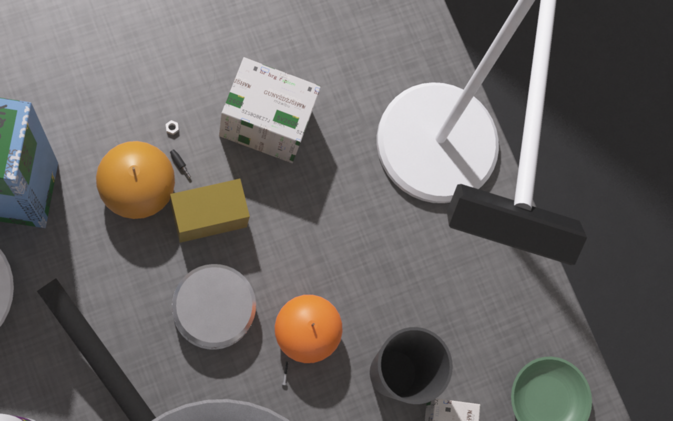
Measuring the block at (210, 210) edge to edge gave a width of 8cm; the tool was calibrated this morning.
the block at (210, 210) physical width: 8cm
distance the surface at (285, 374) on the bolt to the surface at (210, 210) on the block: 20.4cm
